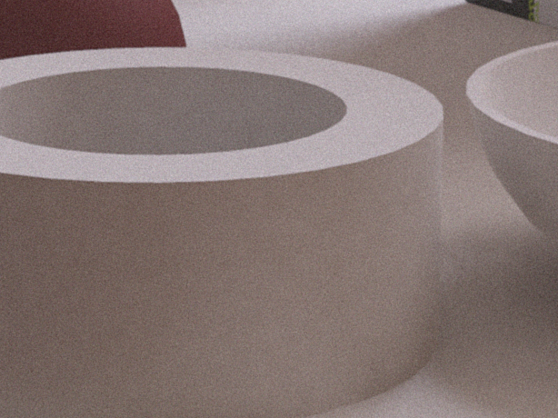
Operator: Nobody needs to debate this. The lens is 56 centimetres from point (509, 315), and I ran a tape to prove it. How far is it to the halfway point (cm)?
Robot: 28 centimetres.
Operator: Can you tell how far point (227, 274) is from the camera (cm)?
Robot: Around 48.3 centimetres.
